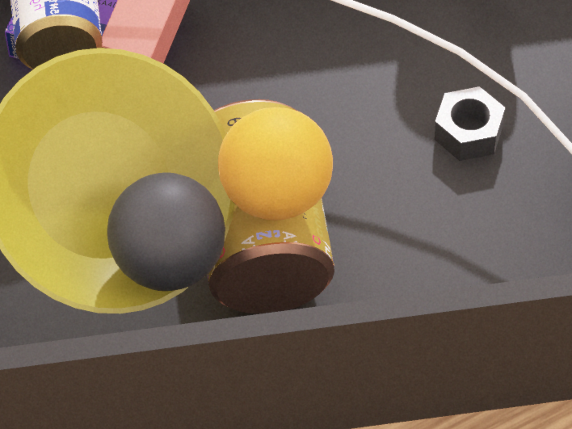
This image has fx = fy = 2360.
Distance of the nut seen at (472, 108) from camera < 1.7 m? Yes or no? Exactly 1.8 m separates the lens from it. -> No
